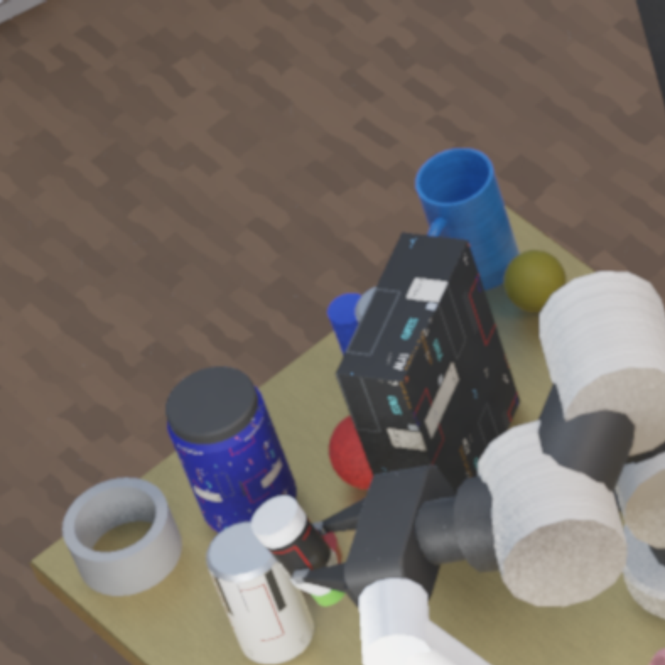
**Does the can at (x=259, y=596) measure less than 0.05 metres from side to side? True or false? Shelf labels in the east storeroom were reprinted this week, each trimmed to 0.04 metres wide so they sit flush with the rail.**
False.

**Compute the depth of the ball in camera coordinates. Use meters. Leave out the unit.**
4.43

